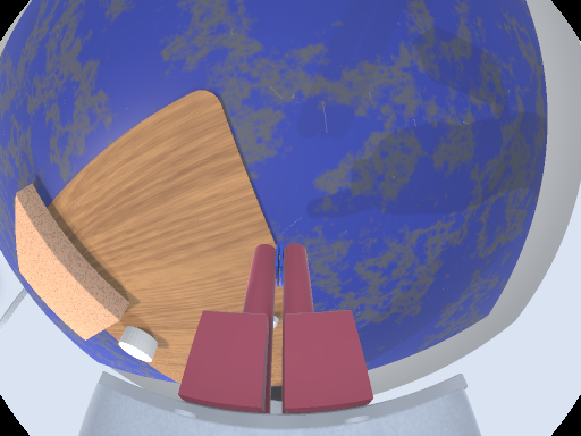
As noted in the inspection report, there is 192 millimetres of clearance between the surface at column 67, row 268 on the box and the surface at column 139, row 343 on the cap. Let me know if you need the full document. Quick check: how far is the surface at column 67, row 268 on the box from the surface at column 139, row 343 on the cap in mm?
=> 192 millimetres
